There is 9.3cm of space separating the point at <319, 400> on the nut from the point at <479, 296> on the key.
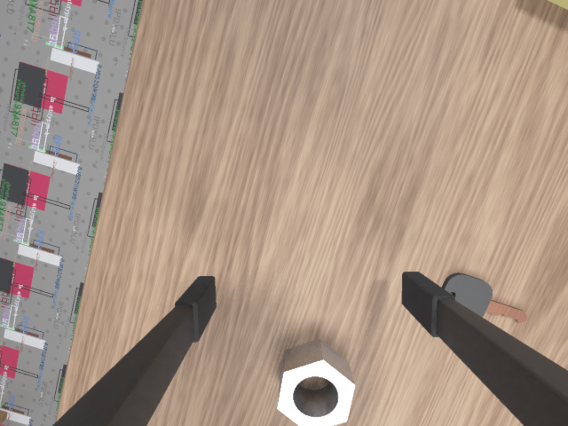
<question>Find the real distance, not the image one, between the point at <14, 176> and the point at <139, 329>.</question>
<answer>108.8cm.</answer>
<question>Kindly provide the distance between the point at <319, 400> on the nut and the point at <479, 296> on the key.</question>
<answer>9.3cm.</answer>
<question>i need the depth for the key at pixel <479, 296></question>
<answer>14.1cm.</answer>
